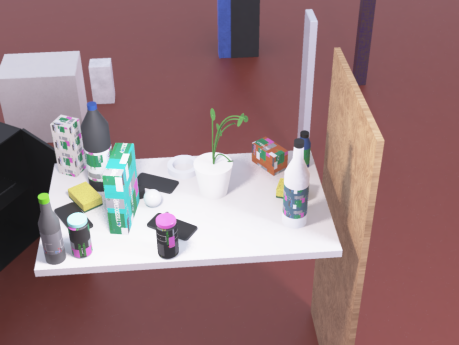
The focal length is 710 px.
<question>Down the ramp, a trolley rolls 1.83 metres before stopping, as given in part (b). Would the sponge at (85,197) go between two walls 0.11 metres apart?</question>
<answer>yes</answer>
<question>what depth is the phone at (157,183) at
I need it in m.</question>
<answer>2.38 metres</answer>
